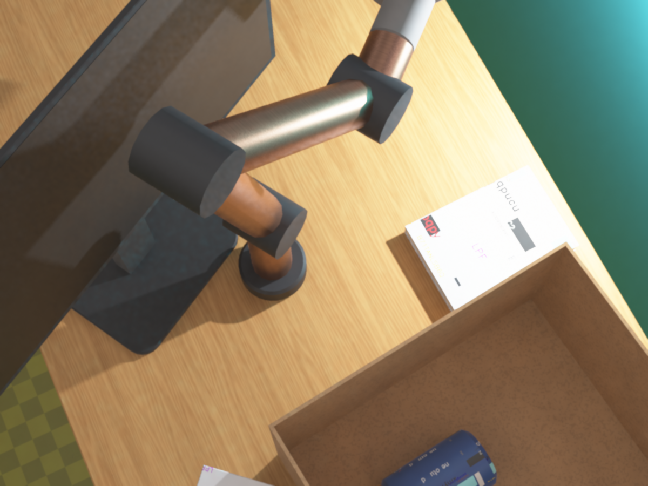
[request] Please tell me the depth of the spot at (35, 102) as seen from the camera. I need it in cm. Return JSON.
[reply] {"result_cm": 151}
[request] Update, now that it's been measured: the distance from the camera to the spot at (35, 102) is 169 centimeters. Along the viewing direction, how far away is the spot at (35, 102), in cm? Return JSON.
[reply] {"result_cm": 169}
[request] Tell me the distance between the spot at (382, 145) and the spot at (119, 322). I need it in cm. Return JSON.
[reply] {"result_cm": 49}
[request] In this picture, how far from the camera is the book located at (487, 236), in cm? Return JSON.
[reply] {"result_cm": 158}
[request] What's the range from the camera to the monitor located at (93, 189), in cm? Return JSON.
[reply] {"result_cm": 127}
